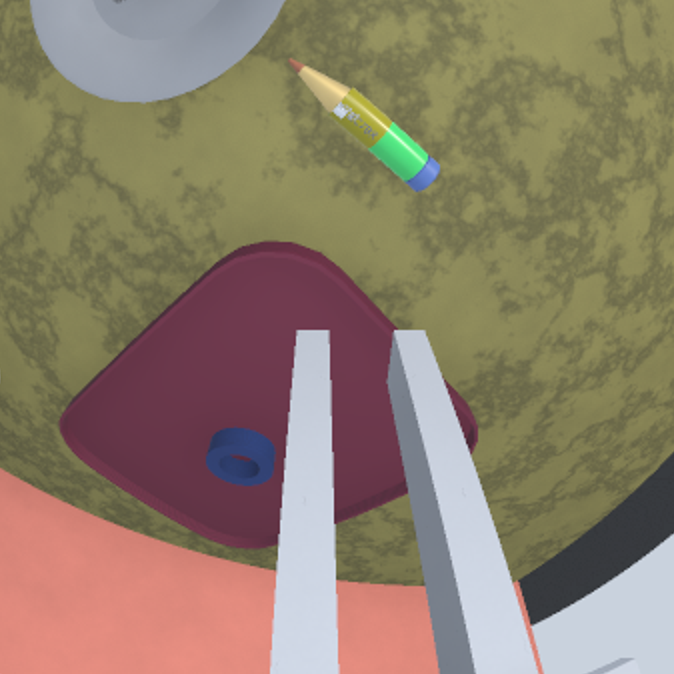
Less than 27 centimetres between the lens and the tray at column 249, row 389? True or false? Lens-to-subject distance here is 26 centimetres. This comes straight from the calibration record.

true

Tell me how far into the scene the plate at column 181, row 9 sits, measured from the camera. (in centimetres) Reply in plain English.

Depth: 13 centimetres.

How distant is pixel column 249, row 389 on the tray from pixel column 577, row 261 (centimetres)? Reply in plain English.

It comes to 22 centimetres.

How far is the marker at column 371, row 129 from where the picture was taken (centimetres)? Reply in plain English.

Depth: 16 centimetres.

